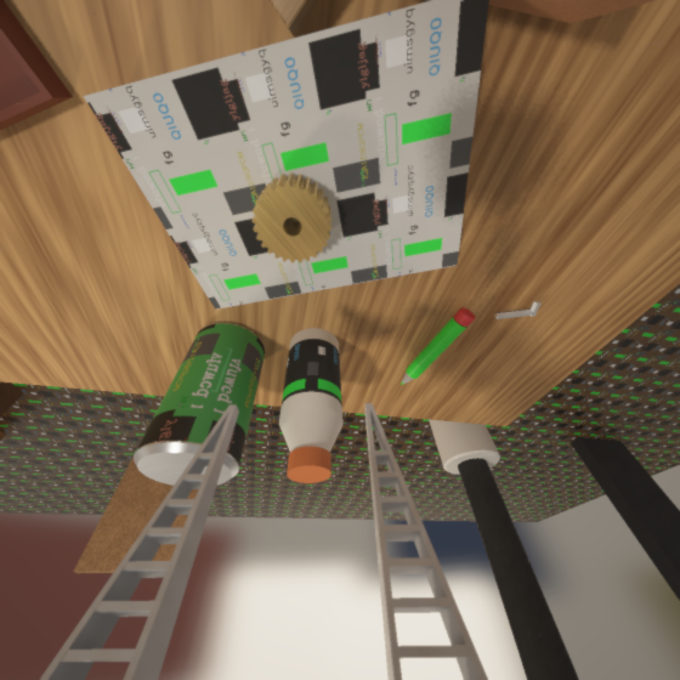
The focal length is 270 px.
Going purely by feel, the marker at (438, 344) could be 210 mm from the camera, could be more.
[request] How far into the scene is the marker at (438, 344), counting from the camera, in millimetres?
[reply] About 263 millimeters
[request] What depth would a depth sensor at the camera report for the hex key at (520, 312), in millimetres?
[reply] About 252 millimeters
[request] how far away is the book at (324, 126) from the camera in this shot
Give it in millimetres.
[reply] About 134 millimeters
